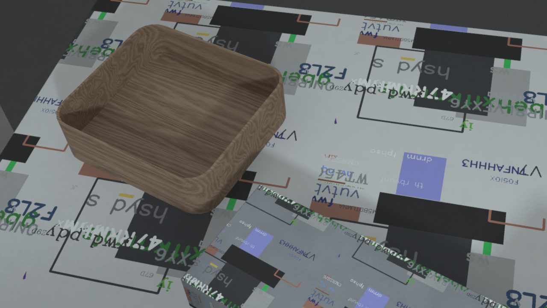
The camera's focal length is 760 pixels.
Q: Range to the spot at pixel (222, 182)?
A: 20 inches.
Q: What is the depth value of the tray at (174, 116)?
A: 22.4 inches.
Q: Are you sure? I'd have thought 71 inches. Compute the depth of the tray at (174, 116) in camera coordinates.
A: 22.4 inches.
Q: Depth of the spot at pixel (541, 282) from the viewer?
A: 18.1 inches.
